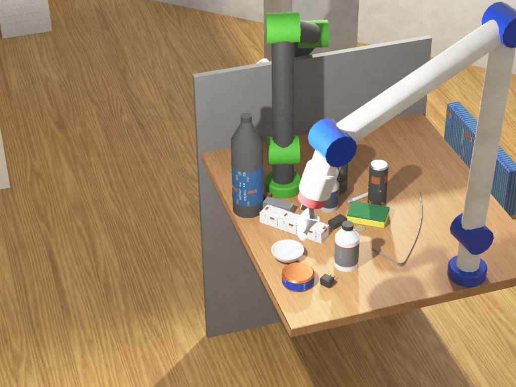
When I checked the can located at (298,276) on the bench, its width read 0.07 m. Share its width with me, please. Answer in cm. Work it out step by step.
Real size = 7.0 cm (from the question)
Answer: 7.0 cm
